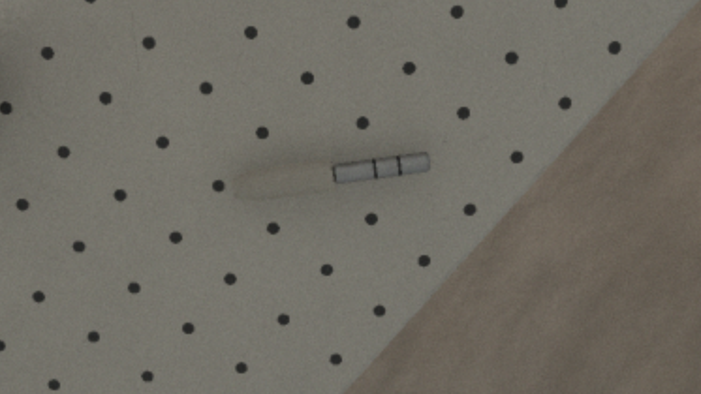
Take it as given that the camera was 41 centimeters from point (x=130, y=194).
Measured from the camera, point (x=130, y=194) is 41 centimeters away.
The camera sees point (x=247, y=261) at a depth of 41.9 centimeters.
